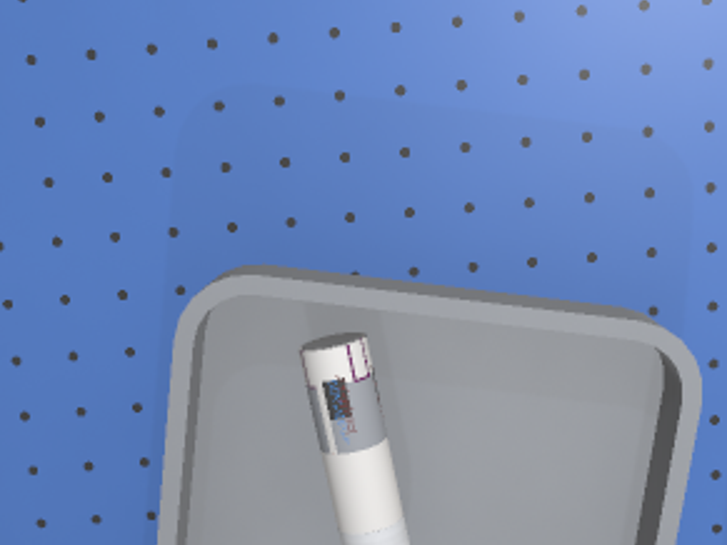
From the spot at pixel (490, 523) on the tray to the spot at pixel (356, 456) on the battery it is 49 mm.
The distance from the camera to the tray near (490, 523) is 289 mm.
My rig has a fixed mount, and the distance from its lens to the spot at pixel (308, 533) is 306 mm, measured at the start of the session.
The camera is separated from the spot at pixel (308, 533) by 306 mm.
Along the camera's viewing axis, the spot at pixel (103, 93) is 293 mm out.
